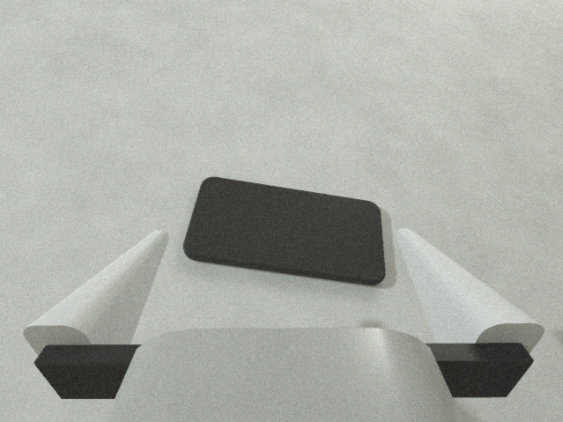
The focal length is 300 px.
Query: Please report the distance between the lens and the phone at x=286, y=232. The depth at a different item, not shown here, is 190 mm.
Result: 234 mm
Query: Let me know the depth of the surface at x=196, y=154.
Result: 272 mm
